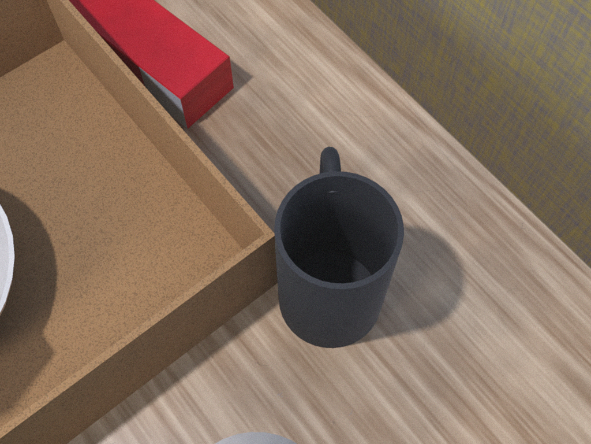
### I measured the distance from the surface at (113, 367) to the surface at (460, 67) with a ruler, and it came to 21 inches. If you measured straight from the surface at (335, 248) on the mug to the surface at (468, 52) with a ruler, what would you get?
Approx. 14.2 inches

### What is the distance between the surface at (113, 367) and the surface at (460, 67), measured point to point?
21 inches

